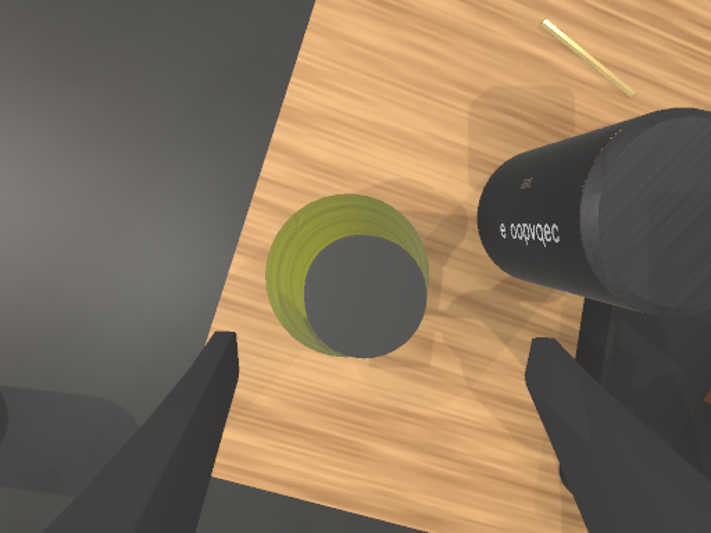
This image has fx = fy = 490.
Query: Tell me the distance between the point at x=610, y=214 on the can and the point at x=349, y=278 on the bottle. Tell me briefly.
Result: Just about 10.3 cm.
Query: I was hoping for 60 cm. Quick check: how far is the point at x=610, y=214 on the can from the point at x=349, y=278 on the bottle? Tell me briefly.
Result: Close to 10.3 cm.
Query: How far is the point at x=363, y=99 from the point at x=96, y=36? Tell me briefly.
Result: approx 13.7 cm
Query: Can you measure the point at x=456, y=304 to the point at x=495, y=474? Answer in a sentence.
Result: That's roughly 10.5 cm.
